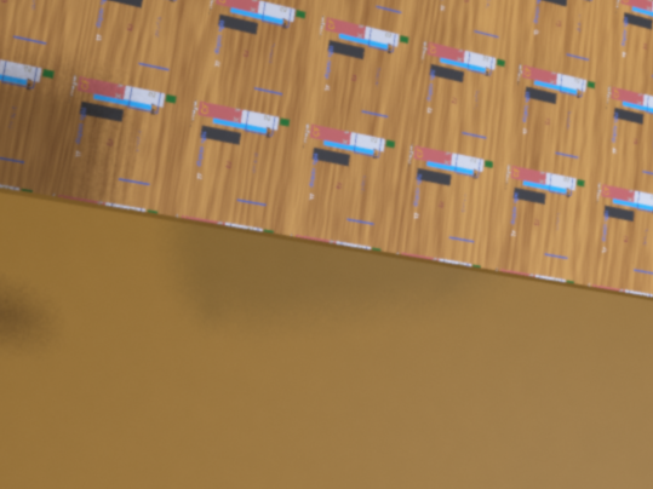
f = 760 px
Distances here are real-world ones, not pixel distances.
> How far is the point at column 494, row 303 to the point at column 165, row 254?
128 mm
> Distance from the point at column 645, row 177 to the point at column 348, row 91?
513 mm
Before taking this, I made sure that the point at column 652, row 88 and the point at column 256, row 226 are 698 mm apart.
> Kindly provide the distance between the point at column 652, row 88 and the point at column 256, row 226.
698 mm
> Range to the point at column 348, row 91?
1104 mm
